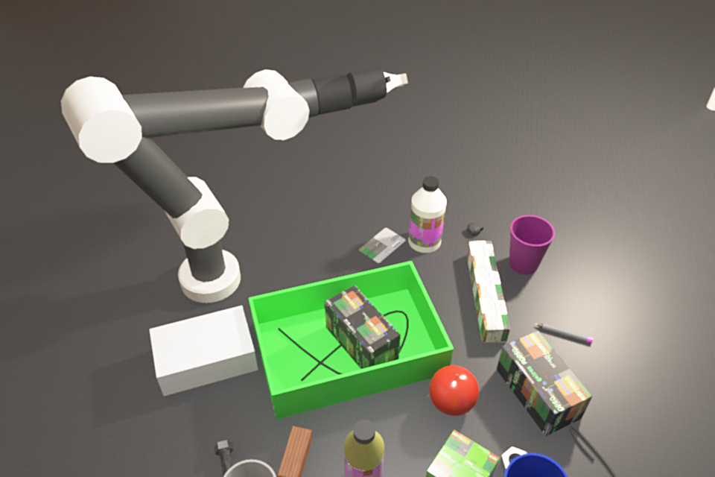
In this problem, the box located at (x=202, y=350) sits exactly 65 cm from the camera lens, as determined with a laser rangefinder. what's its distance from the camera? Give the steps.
Distance from the camera = 65.0 cm (as stated)
Answer: 65.0 cm
